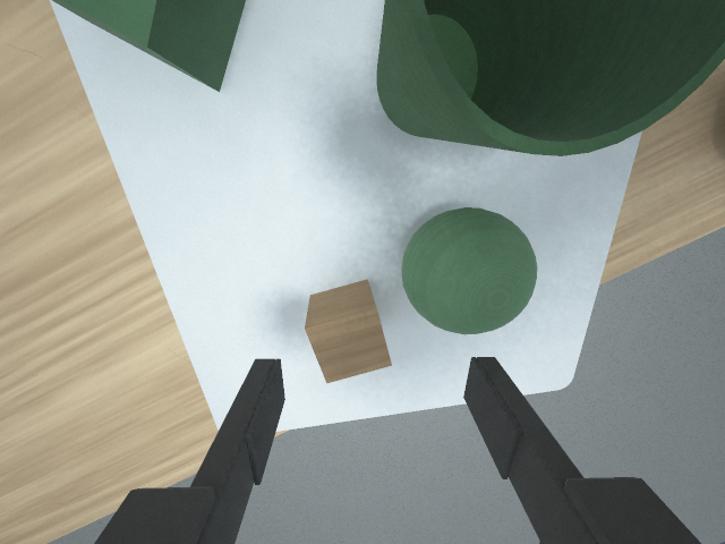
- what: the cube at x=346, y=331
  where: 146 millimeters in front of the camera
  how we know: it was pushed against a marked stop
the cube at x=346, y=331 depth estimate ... 146 millimeters.
